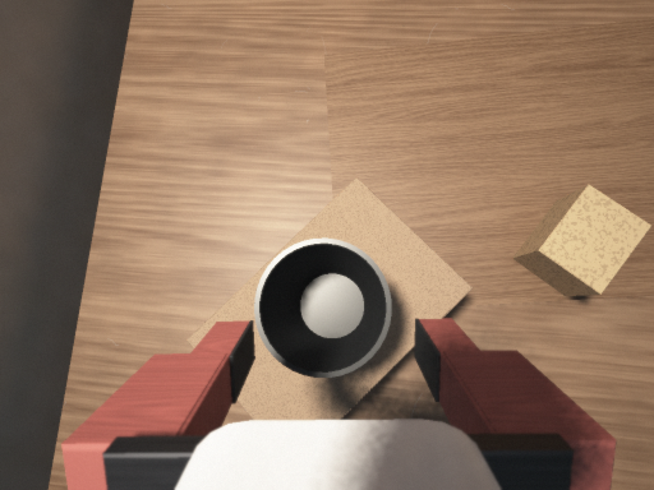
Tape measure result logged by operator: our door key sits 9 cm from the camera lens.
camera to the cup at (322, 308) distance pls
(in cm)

28.8 centimetres.

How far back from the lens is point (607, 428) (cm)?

31.8 centimetres.

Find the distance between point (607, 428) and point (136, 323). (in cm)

43.4 centimetres.

